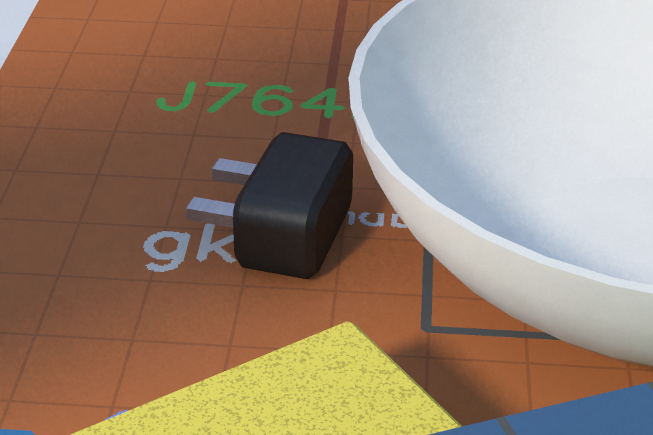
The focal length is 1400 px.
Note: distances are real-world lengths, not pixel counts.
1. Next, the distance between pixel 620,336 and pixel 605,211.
Measured point to point, pixel 620,336 and pixel 605,211 are 10.7 centimeters apart.
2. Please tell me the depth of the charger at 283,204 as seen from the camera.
Measured from the camera, the charger at 283,204 is 38.8 centimeters away.
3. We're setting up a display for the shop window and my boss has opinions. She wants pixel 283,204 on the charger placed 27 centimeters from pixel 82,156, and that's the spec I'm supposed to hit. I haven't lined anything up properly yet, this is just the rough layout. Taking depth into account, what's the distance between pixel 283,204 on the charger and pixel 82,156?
The segment joining pixel 283,204 on the charger and pixel 82,156 has a length of 9.6 centimeters.
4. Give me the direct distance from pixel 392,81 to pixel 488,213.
Measured point to point, pixel 392,81 and pixel 488,213 are 4.9 centimeters apart.
